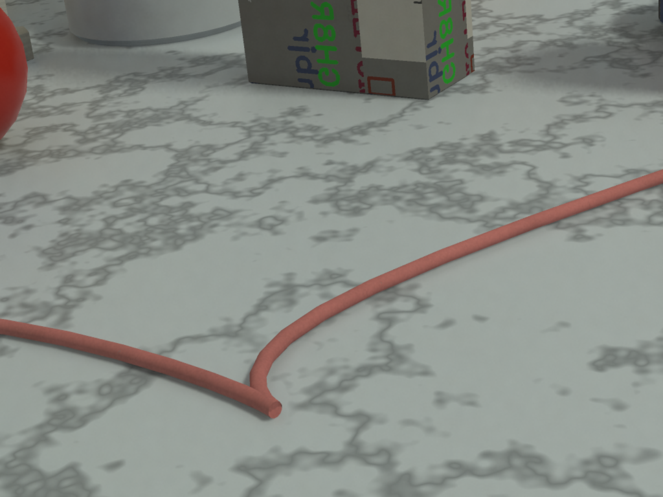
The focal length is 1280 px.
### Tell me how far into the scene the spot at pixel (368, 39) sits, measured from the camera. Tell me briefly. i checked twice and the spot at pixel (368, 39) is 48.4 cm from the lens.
48.4 cm, as you mentioned.

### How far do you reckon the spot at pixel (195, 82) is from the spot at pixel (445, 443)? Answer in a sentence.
I get 30.1 cm.

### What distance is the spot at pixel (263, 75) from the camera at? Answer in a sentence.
It's 51.9 cm away.

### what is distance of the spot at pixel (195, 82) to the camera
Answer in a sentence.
It's 53.4 cm away.

